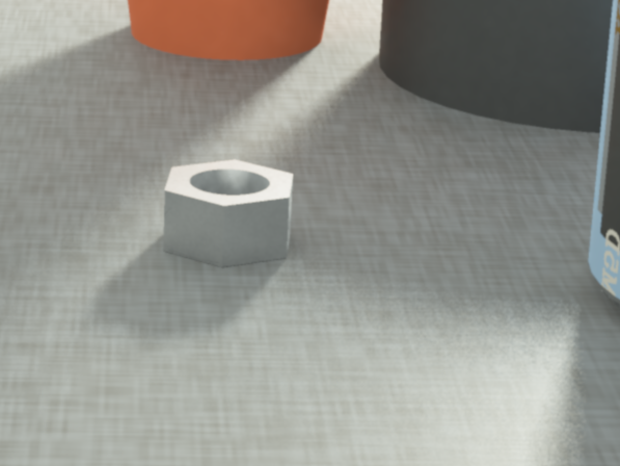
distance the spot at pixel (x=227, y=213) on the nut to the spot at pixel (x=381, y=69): 16 cm
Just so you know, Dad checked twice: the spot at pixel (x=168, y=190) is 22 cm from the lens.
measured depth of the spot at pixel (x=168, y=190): 22 cm
